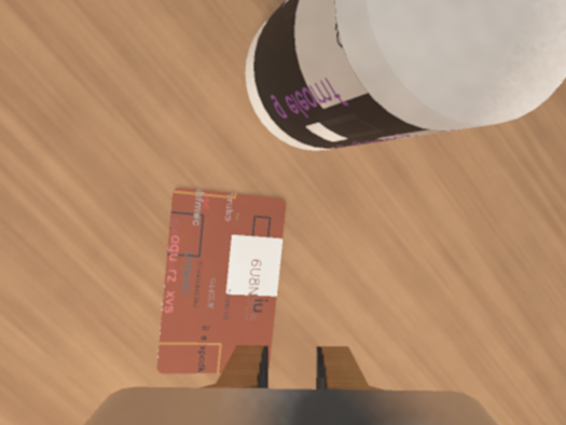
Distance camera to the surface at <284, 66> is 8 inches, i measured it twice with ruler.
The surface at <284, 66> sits 8 inches from the camera.
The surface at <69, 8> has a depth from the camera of 9.2 inches.
